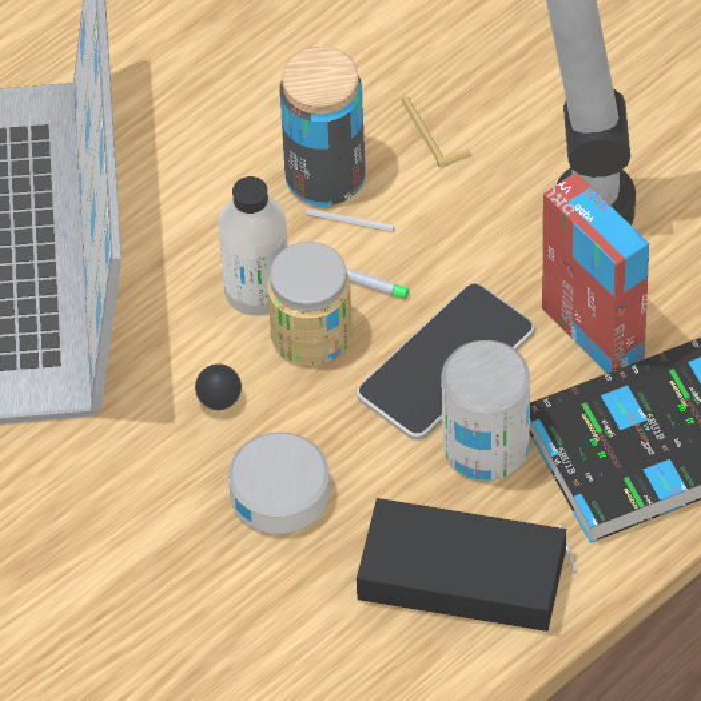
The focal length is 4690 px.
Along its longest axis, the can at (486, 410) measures 0.12 metres.
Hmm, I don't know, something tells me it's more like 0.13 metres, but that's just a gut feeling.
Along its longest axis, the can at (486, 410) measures 0.12 metres.
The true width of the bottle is 0.06 metres.
